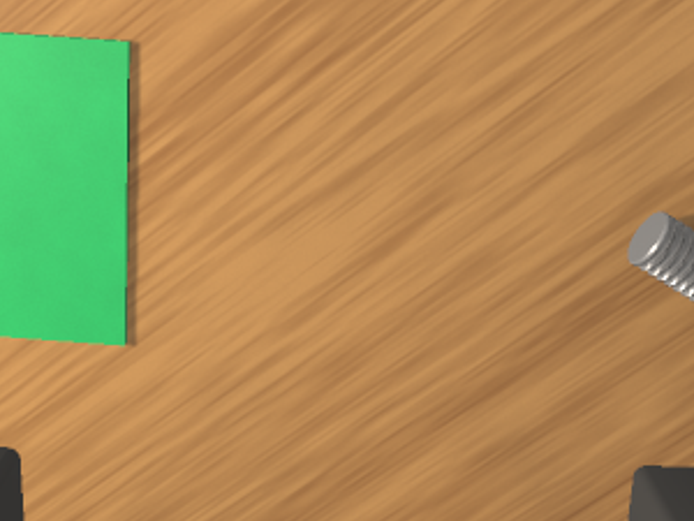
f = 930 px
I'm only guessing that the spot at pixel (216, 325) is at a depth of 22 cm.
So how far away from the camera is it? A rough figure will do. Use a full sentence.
The spot at pixel (216, 325) has a depth from the camera of 26 cm.
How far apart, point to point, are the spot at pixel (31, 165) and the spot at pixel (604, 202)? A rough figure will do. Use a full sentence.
As the crow flies, the spot at pixel (31, 165) to the spot at pixel (604, 202) is 15 cm.
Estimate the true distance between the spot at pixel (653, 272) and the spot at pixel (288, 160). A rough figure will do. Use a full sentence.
The Euclidean distance from the spot at pixel (653, 272) to the spot at pixel (288, 160) measures 10 cm.
